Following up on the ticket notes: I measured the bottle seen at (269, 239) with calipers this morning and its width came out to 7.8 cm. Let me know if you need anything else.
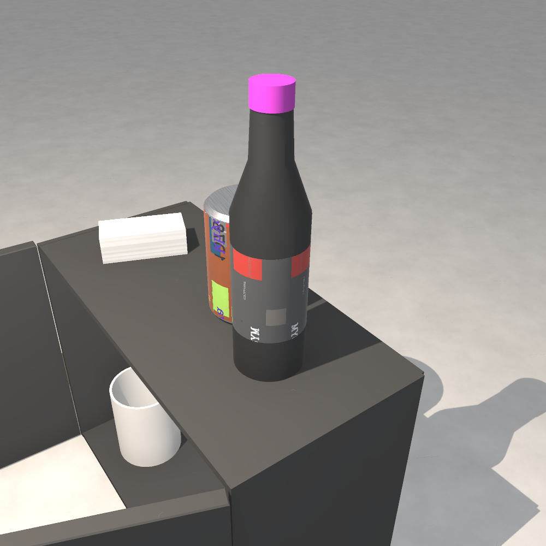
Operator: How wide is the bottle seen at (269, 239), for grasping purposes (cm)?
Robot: 7.8
